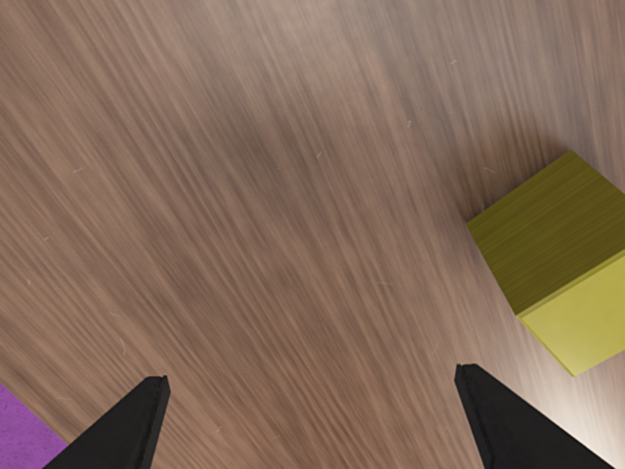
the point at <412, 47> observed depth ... 18.1 cm
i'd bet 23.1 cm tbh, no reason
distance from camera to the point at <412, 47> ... 18.1 cm
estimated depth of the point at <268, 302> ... 23.8 cm
